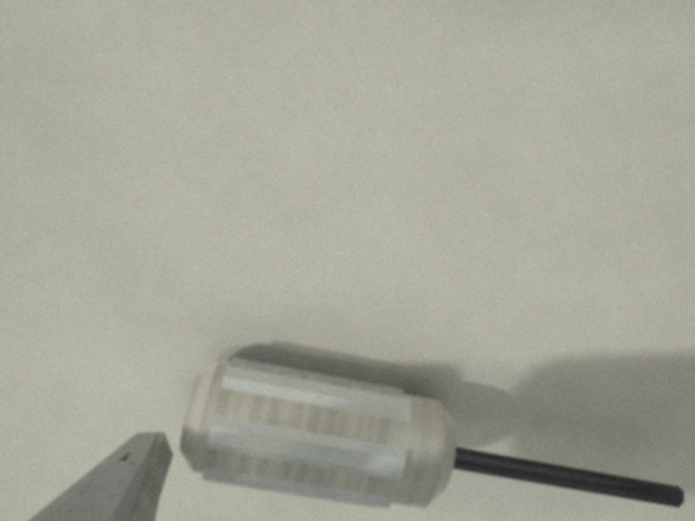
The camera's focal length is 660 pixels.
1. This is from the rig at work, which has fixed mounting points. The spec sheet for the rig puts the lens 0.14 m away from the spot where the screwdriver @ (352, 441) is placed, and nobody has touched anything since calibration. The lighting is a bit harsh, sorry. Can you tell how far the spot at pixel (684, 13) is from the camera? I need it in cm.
10.1
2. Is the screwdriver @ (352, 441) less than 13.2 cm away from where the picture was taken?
No.
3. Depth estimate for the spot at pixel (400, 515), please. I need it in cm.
19.5
